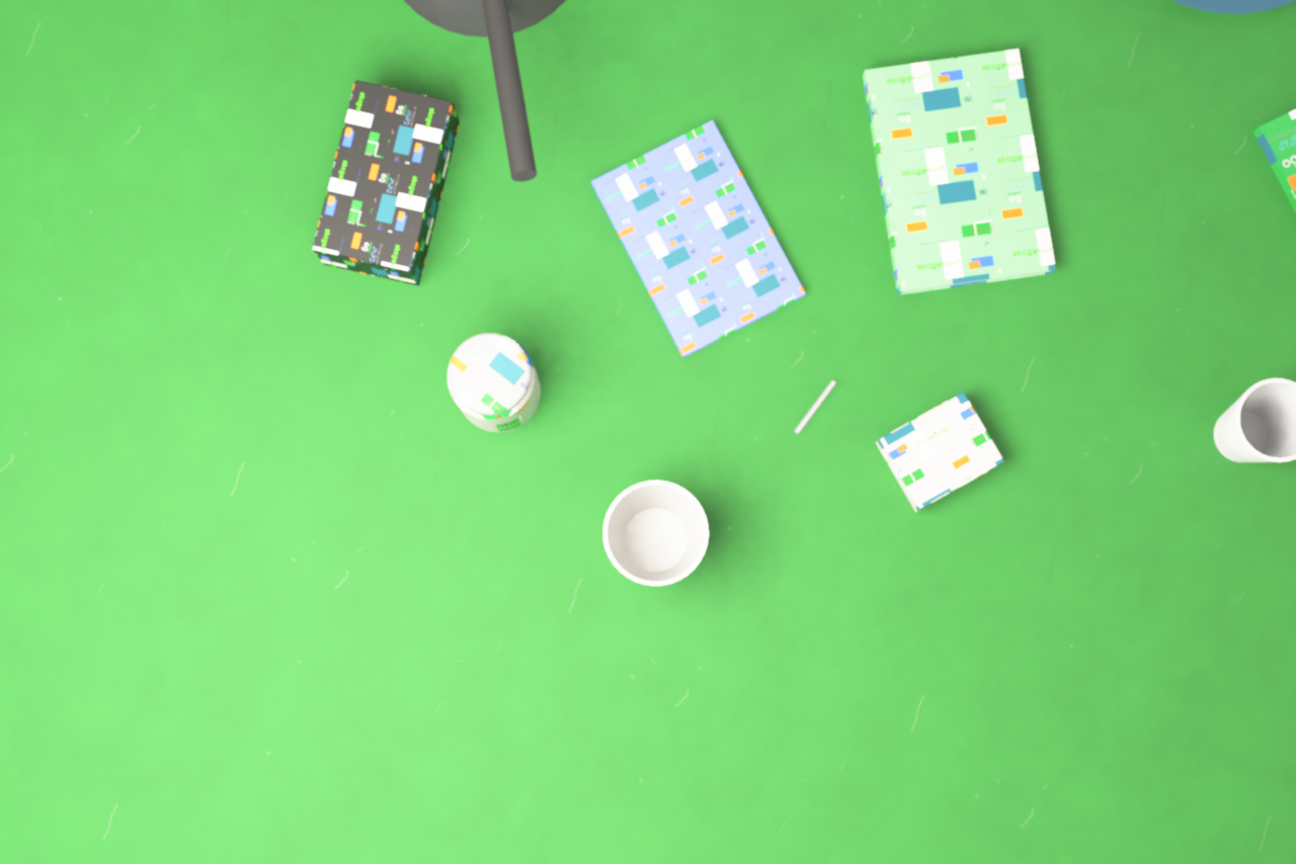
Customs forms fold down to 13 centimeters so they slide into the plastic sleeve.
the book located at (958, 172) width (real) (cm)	14
